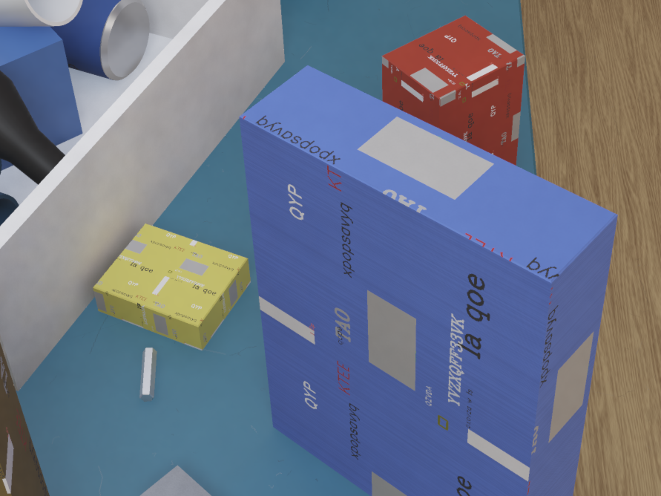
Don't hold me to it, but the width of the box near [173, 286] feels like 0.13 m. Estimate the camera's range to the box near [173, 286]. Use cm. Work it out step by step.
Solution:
Real size ~ 9.2 cm
Edge pixels: (113, 262), (232, 307)
Size in the image = sqrt((232 - 113)**2 + (307 - 262)**2) = 127 px
Focal length ~ 1270 px
Distance from the camera = focal length * real size / size in the image = 1270 * 9.2 / 127 = 92.0 cm
